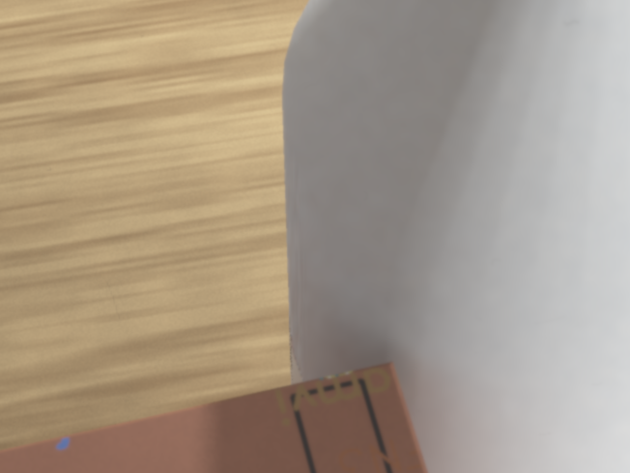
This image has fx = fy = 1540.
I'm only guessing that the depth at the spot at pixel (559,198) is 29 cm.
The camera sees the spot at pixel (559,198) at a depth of 22.7 cm.
